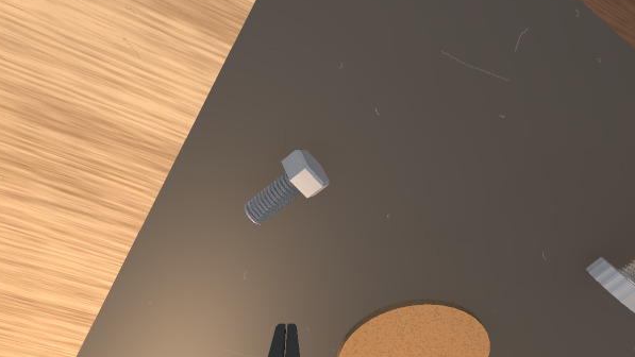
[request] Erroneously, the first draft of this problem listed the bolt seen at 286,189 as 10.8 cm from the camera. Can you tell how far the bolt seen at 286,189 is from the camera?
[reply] 15.3 cm.
